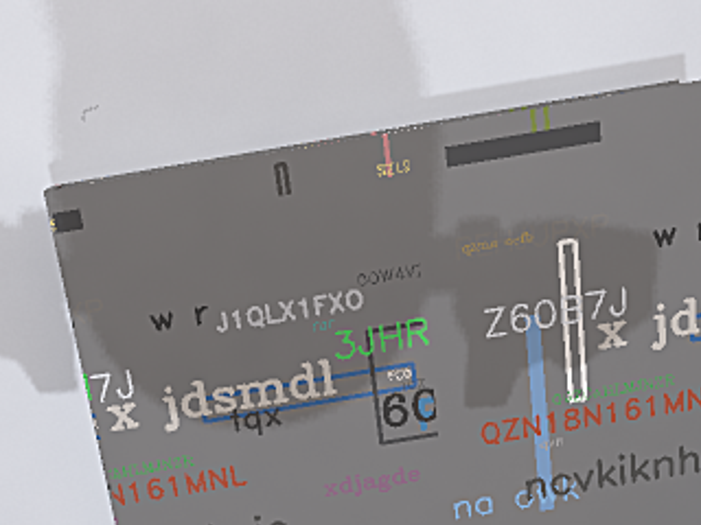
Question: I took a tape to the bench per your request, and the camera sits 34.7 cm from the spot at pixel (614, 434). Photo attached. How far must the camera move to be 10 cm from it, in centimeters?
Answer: 24.7 cm

